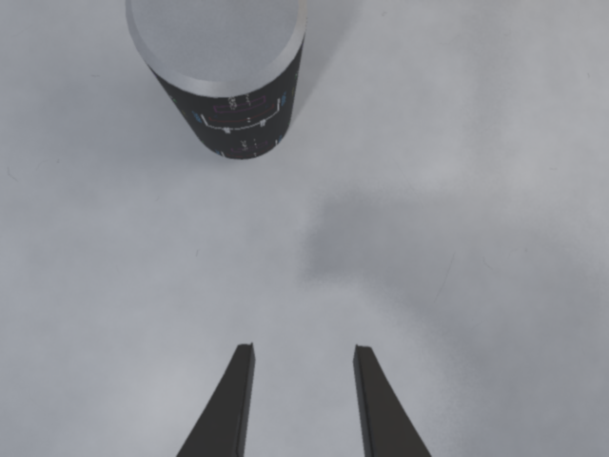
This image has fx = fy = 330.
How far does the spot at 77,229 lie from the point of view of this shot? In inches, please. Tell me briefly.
I'd say 8.7 inches.
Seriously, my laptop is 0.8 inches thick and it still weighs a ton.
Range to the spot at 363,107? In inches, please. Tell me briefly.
About 9.7 inches.
